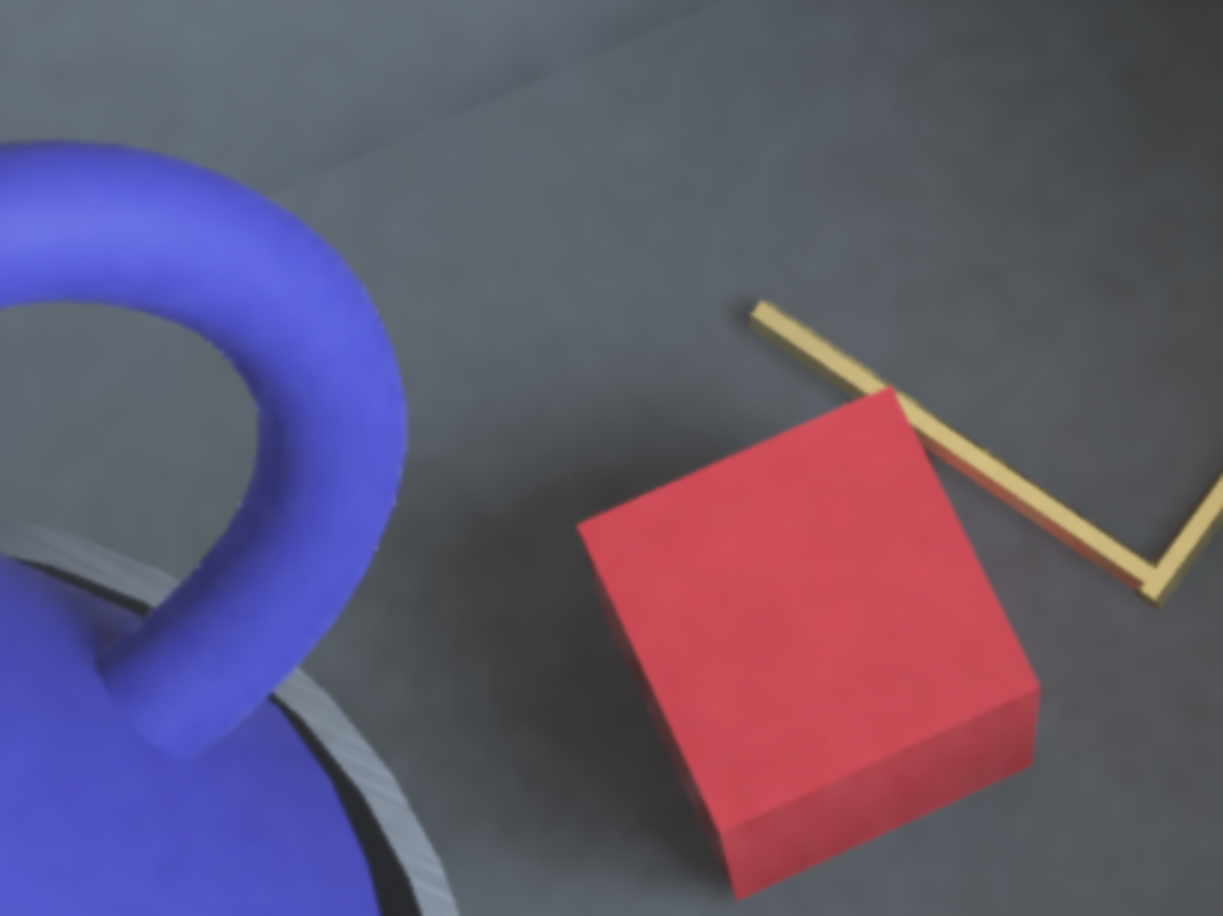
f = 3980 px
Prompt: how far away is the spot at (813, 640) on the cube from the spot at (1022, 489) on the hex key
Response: Somewhere around 0.04 meters.

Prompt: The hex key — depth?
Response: Somewhere near 0.375 meters.

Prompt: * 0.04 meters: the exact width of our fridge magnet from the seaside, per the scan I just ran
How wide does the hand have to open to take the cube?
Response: It measures about 0.031 meters.

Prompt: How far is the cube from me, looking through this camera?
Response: The depth is 0.343 meters.

